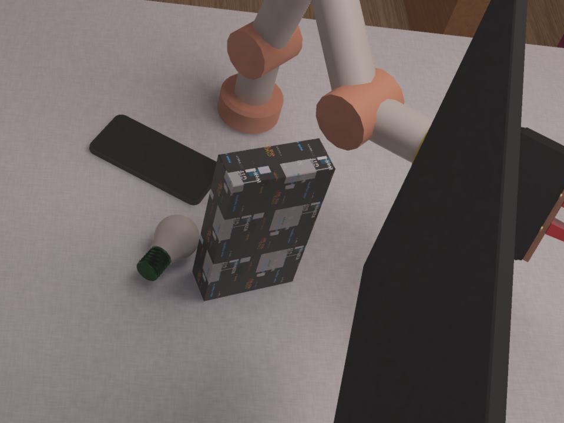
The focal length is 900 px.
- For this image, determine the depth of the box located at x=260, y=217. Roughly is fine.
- Around 33 inches
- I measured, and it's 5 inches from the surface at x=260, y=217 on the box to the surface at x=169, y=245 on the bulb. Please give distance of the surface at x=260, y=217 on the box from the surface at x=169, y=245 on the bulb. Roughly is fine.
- 5 inches
